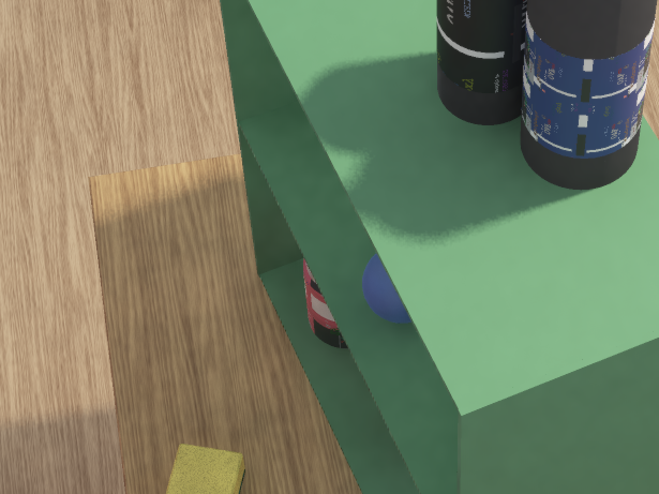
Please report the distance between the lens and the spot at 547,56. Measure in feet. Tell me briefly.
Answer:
Roughly 4.7 feet from the viewpoint.
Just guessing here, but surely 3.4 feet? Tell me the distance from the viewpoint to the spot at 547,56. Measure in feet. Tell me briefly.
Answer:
The spot at 547,56 sits about 4.7 feet away.
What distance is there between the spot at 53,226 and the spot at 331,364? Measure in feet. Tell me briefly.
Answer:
Around 3.3 feet.
